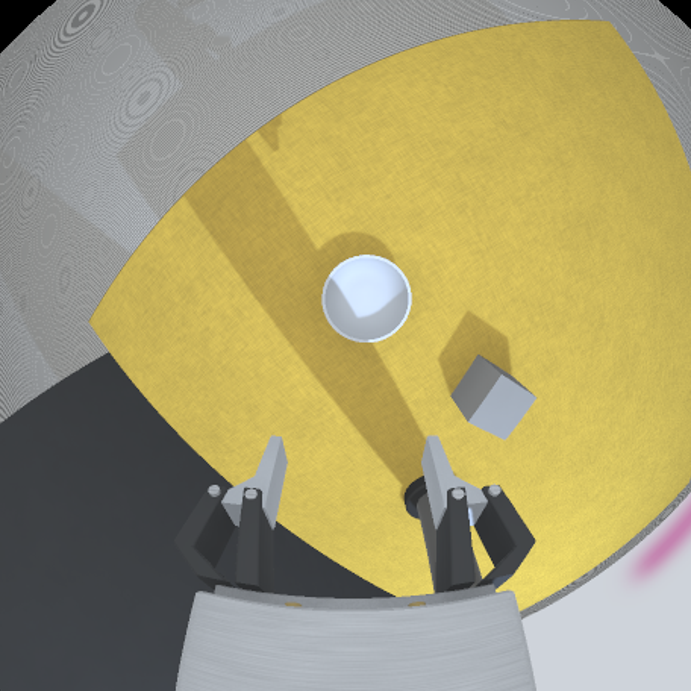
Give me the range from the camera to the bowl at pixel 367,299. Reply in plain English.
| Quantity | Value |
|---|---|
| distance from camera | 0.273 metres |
Depth: 0.273 metres.
